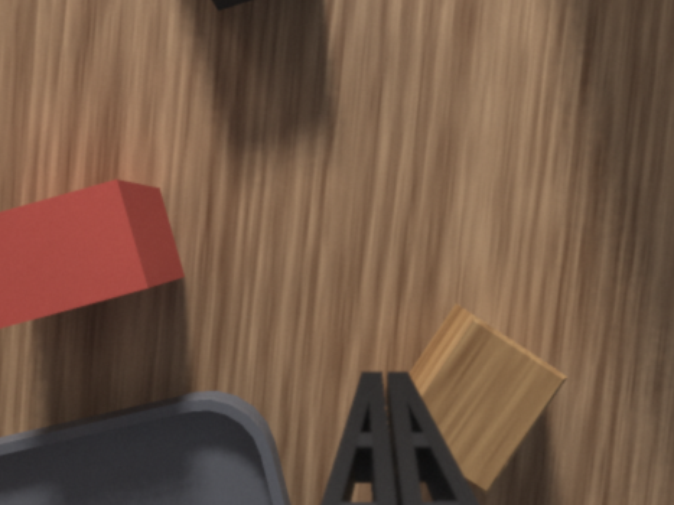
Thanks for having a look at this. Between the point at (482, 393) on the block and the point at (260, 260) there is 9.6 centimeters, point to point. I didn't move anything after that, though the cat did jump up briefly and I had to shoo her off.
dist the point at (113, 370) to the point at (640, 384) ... 20.4 centimeters.
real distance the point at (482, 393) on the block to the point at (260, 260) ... 9.6 centimeters.
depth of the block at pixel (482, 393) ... 22.1 centimeters.
